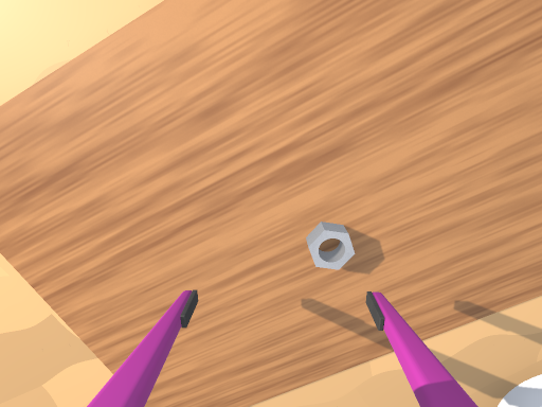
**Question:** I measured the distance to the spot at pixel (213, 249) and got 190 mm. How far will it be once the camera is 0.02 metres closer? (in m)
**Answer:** 0.17 metres

